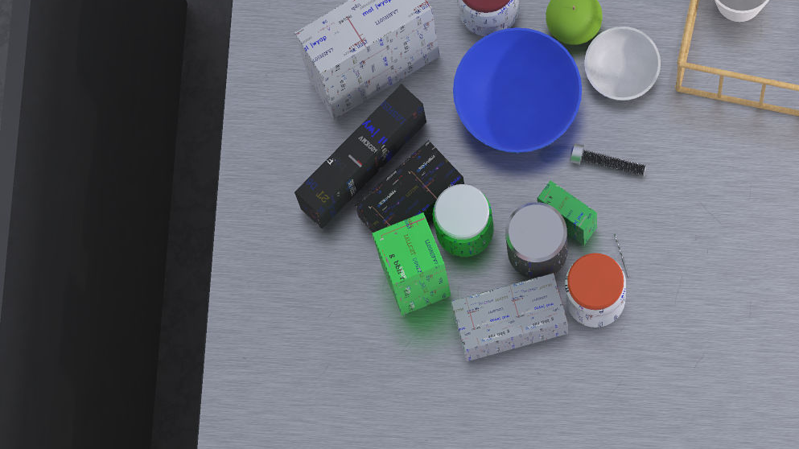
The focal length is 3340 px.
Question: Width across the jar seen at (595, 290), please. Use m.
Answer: 0.07 m or so.

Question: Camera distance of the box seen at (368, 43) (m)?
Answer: Around 3.95 m.

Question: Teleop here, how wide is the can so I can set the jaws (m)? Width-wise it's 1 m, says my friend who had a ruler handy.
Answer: I think there's been a mix-up: it looks like 0.07 m, not 1 m.

